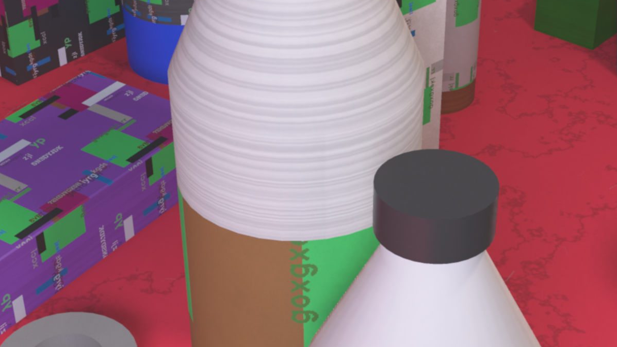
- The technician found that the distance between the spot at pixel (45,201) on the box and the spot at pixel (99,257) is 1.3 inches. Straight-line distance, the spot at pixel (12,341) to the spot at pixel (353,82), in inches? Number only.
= 7.8
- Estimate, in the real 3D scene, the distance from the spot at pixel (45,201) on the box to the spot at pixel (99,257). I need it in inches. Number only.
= 1.3
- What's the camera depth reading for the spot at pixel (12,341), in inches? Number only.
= 16.5
